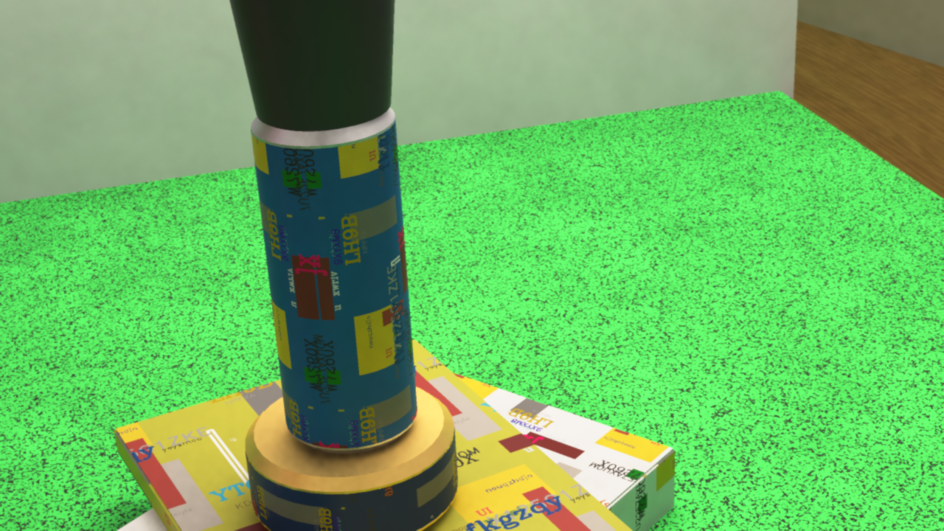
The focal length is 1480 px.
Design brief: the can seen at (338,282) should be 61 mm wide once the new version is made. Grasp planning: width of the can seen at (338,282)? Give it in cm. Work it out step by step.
Distance ≈ 56.0 cm
Edge pixels: (270, 287), (406, 277)
Span in pixels = √((406 - 270)² + (287 - 277)²) = 136 px
Actual span = distance × span in pixels / focal length = 56.0 × 136 / 1480 = 5.1 cm
